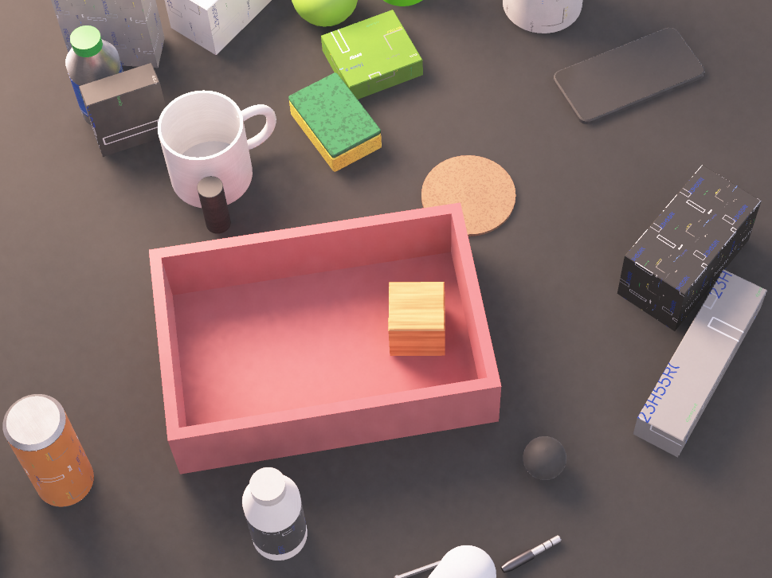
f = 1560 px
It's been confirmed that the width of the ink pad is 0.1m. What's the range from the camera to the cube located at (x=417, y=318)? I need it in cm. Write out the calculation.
True size ≈ 5.2 cm
Opposite edges: (389, 318), (444, 318)
Apparent size = 444 - 389 = 55 px
Distance from the camera = focal length × true size / apparent size = 1560 × 5.2 / 55 = 147.5 cm
